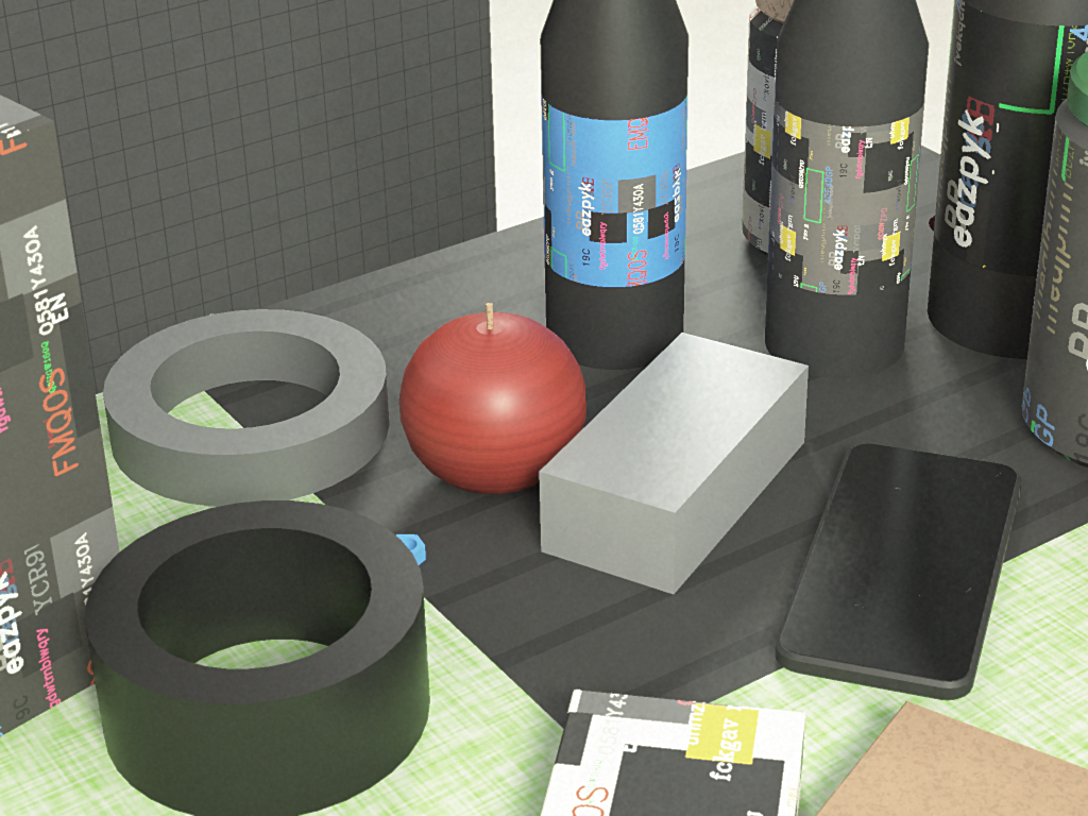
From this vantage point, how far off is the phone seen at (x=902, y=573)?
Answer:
Roughly 764 mm
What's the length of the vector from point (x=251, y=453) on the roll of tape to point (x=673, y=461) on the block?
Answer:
Roughly 162 mm
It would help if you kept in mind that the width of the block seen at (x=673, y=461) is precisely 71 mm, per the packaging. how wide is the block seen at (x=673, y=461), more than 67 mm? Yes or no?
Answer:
Yes
